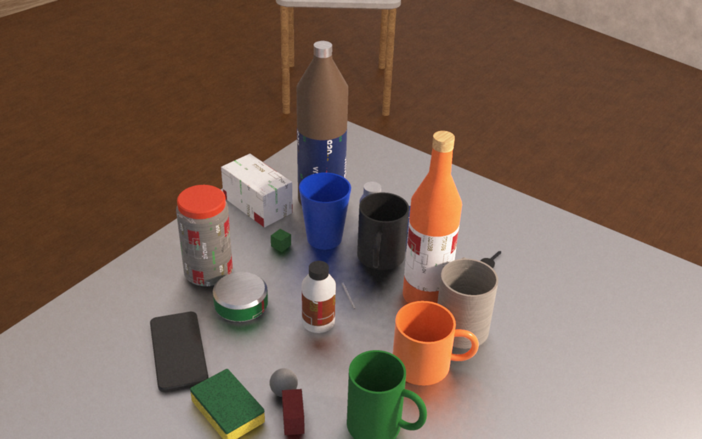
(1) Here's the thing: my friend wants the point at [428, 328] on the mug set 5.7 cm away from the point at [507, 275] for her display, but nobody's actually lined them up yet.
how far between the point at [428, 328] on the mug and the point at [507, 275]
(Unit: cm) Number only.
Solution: 22.1
